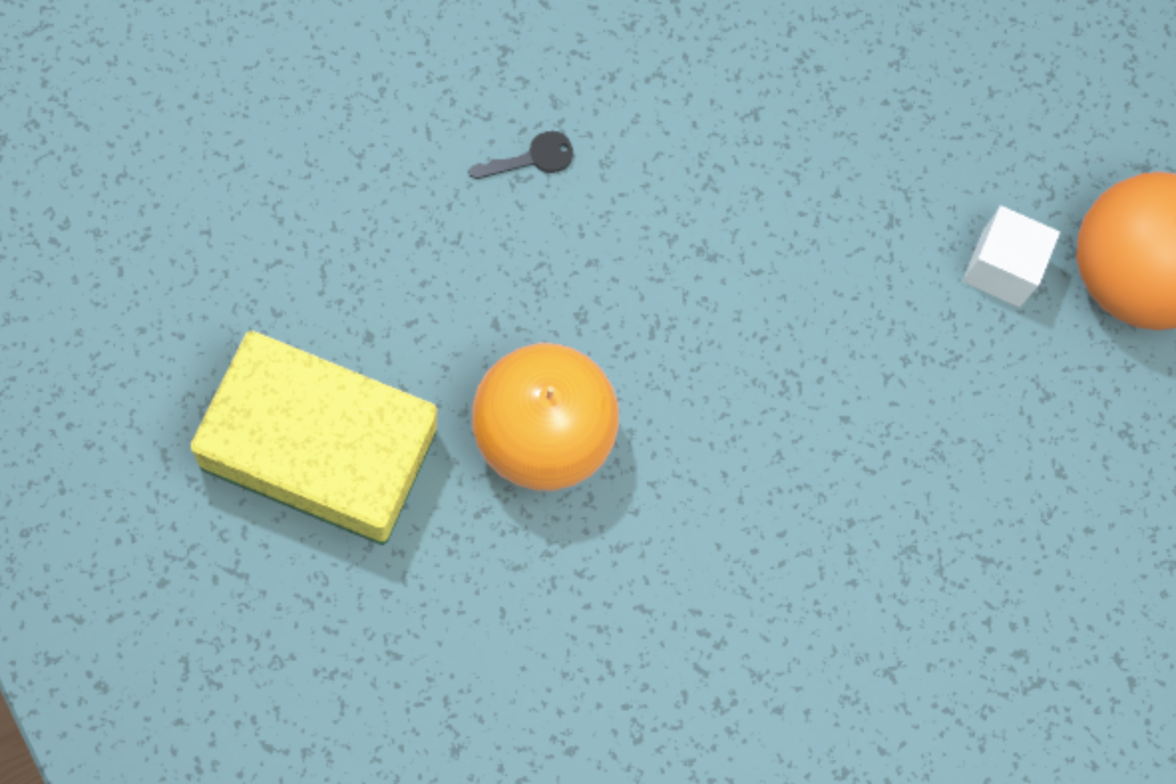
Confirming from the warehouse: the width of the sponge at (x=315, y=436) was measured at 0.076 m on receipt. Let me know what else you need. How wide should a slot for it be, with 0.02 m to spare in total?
That comes to 0.096 m.
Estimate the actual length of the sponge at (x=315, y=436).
It's 0.113 m long.
